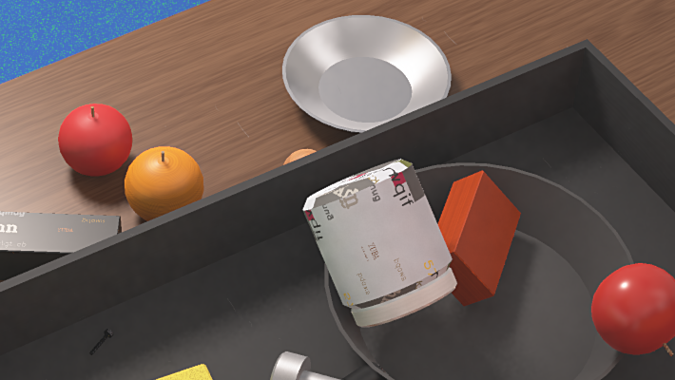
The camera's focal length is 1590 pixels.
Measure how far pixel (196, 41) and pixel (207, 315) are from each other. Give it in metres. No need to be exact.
0.3 meters
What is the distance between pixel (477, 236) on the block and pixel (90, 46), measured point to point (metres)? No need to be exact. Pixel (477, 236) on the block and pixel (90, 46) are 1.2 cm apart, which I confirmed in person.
I think there's been a mix-up: it looks like 1.2 meters, not 1.2 cm.
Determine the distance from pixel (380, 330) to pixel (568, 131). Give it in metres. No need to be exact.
0.3 meters
